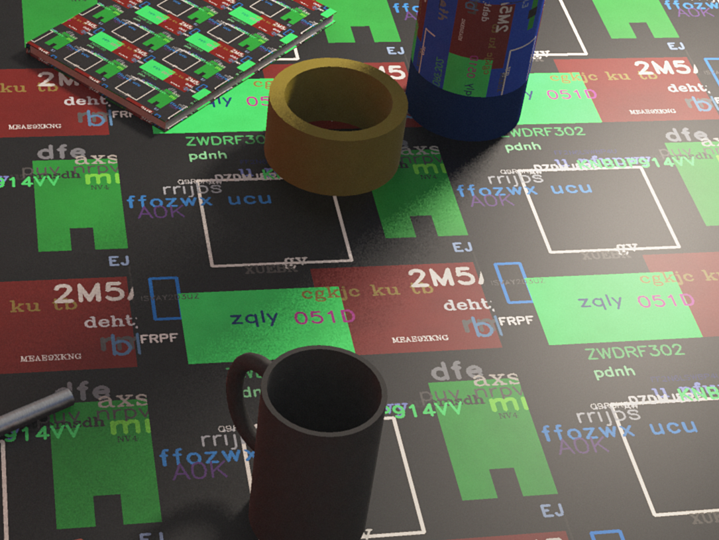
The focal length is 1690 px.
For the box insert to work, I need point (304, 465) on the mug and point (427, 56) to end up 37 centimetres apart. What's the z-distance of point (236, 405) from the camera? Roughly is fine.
96 centimetres
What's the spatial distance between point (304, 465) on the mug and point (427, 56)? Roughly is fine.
42 centimetres
